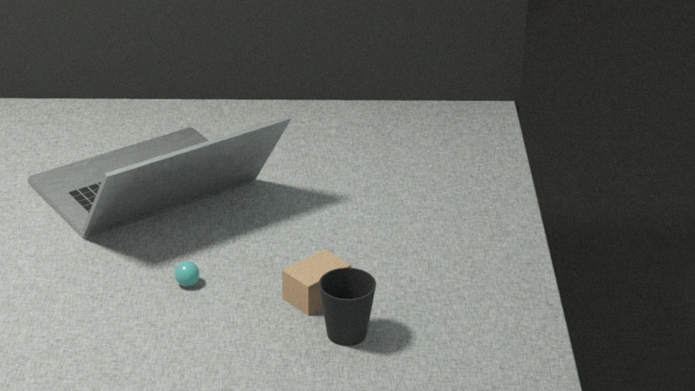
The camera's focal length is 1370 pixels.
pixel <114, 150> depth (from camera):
8.3ft
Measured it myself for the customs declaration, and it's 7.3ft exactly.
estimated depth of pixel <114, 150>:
7.3ft
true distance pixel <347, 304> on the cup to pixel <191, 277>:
0.9ft
